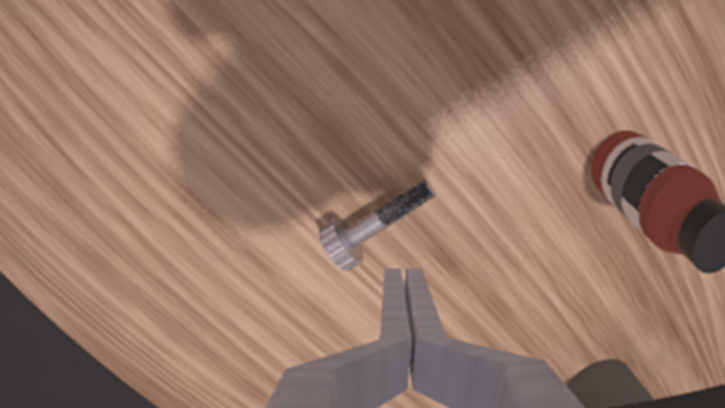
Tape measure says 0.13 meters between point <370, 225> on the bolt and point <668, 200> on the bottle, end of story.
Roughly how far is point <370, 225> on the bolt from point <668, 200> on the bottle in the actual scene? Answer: According to the information above, 0.13 meters.
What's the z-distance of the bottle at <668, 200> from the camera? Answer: The depth is 0.159 meters.
